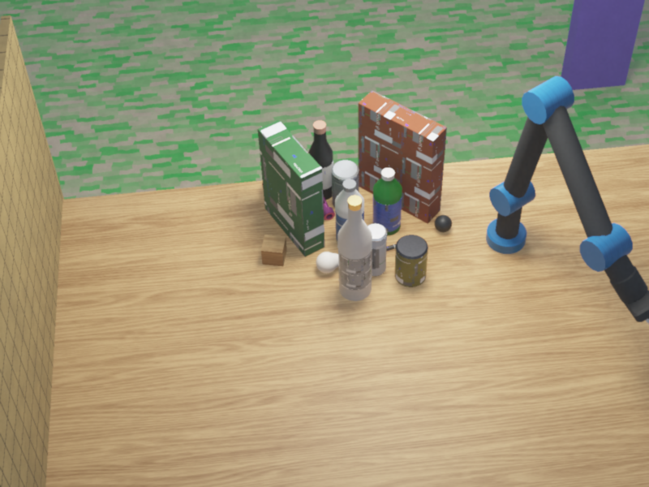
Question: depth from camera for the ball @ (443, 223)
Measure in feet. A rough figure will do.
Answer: approx. 9 ft

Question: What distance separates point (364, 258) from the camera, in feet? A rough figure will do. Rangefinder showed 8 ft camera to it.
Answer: 8 ft

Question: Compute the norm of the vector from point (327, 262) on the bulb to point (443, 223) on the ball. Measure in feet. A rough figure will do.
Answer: approx. 1 ft

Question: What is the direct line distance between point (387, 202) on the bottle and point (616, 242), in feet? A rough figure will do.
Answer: approx. 2 ft

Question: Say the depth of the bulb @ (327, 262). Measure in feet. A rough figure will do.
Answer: approx. 8 ft

